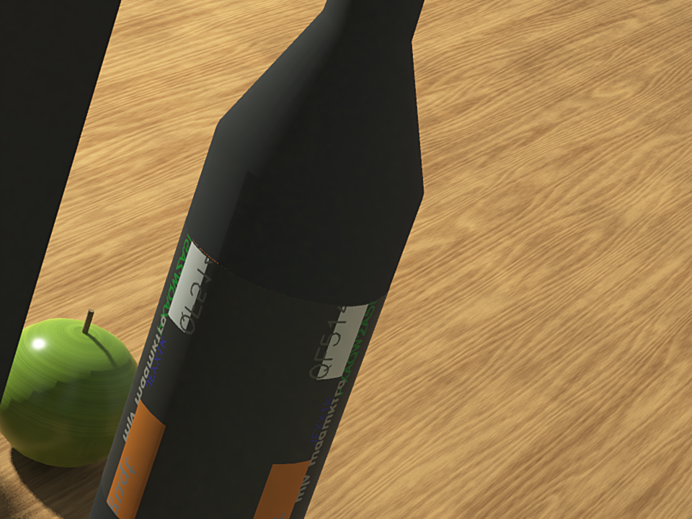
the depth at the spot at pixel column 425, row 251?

122.5 cm

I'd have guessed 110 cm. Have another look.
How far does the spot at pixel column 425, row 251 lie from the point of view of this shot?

122.5 cm

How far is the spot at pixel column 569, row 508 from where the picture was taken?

101.4 cm

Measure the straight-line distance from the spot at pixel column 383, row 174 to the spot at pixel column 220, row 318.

7.5 cm

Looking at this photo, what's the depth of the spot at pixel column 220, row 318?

76.7 cm

